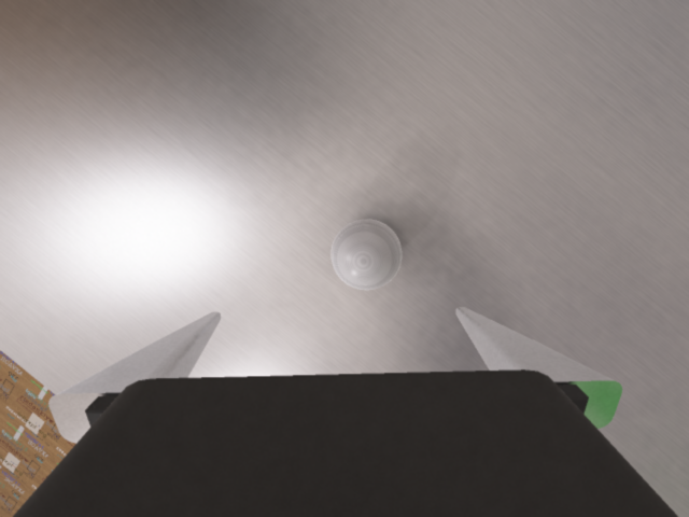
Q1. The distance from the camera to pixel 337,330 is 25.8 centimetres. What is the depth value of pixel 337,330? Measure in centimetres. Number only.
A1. 25.8

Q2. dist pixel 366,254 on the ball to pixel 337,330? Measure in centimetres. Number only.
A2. 9

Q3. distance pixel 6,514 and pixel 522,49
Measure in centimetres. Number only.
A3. 224.6

